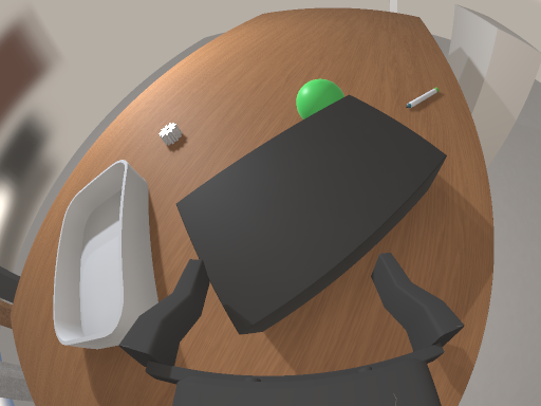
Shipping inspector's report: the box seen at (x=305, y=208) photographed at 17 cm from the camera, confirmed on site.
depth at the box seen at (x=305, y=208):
17 cm
